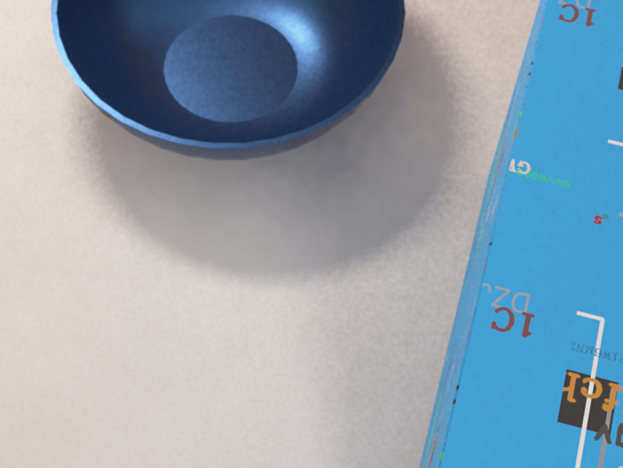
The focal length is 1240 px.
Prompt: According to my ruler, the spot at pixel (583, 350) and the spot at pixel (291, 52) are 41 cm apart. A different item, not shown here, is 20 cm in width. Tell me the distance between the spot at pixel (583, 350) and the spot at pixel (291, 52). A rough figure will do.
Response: 41 cm.

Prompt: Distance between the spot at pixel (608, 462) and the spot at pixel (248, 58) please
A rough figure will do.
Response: 45 cm.

